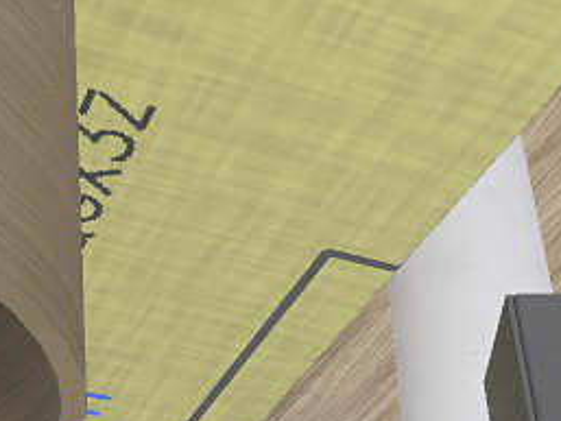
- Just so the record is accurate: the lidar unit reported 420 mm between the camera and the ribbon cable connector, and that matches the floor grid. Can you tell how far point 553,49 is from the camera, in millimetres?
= 227
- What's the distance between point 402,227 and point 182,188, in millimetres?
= 55
